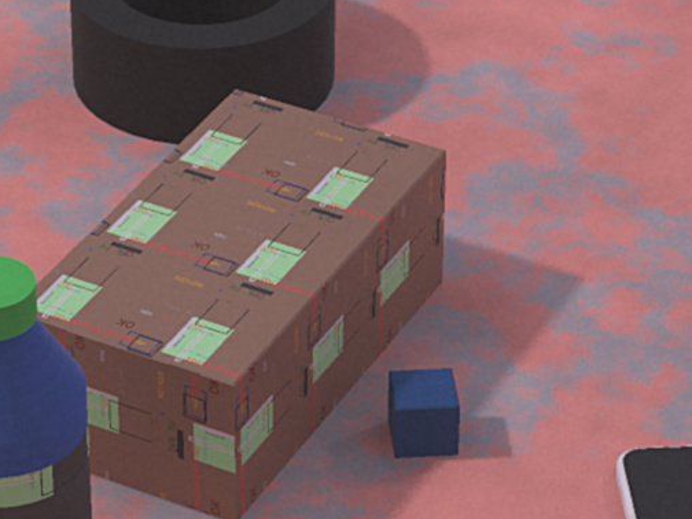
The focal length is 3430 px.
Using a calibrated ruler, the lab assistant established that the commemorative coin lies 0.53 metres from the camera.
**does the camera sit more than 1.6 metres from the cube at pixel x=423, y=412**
No

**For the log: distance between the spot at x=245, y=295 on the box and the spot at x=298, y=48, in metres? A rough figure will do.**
0.2

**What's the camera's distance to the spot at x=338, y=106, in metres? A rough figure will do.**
1.5

